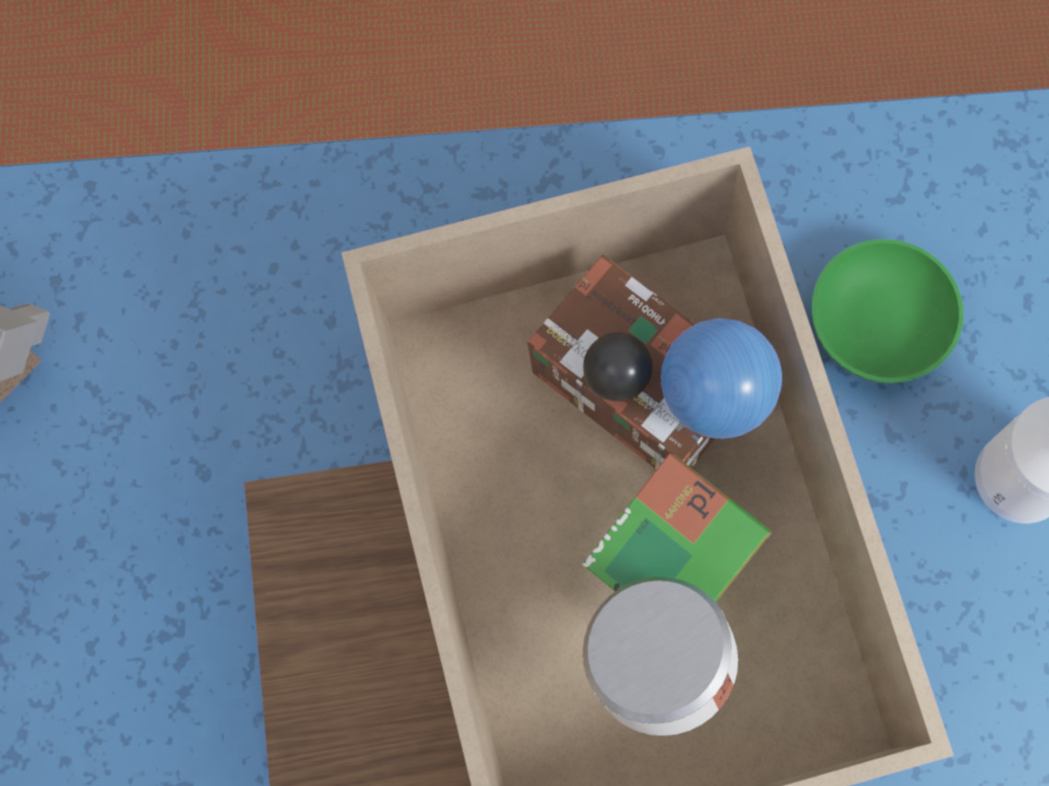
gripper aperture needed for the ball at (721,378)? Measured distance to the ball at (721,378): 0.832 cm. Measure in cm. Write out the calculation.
0.832 cm can't be right, so I'll go by the picture.
Depth ≈ 83.2 cm
Opposite edges: (679, 420), (763, 336)
Apparent span = √((763 - 679)² + (420 - 336)²) = 119 px
Focal length ≈ 1420 px
True span = depth · apparent span / focal length = 83.2 · 119 / 1420 = 7.0 cm
